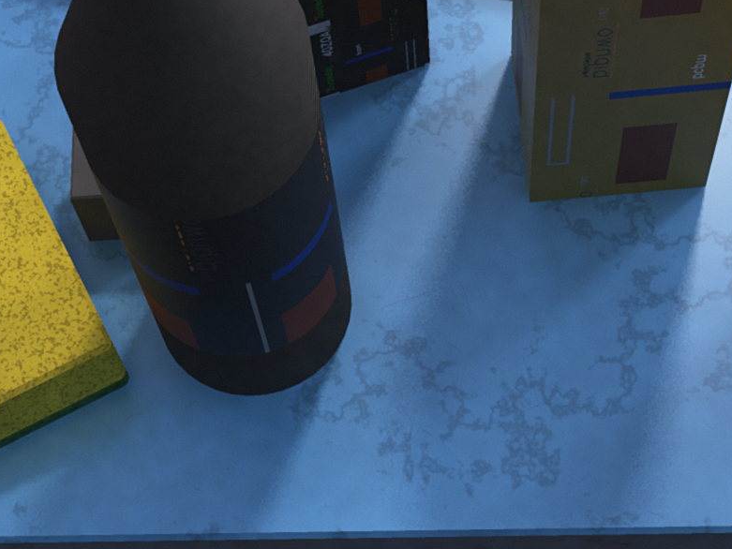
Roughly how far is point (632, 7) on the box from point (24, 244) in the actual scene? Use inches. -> 9.5 inches
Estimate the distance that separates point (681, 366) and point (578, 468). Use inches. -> 2.2 inches
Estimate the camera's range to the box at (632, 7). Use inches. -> 22.5 inches
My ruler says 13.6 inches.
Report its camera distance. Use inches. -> 13.6 inches
